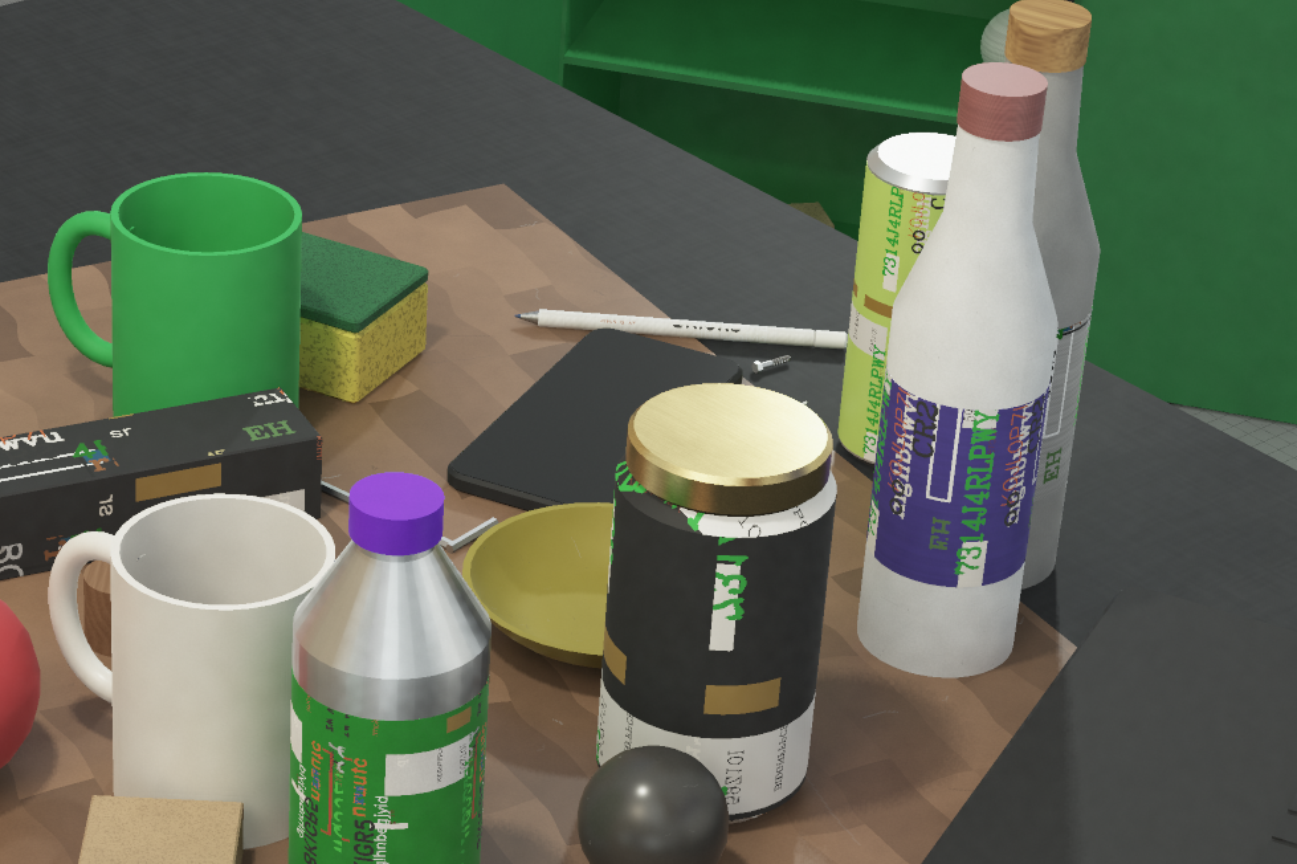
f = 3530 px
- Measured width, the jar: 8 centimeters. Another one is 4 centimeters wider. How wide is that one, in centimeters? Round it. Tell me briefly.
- Going by the figure you gave, it's 12 centimeters.
